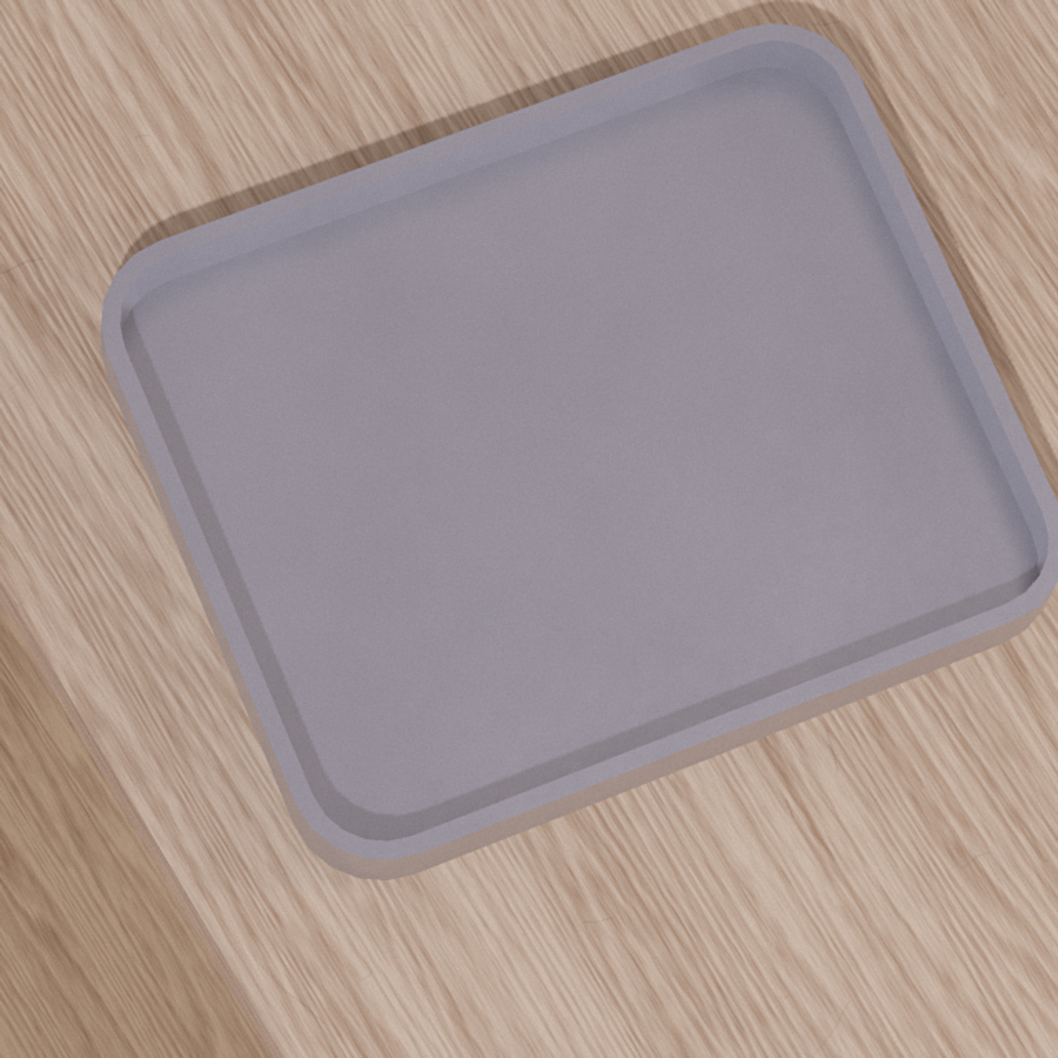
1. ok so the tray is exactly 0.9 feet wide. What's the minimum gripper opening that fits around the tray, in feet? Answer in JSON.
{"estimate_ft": 0.9}
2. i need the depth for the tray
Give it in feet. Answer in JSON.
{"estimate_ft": 6}
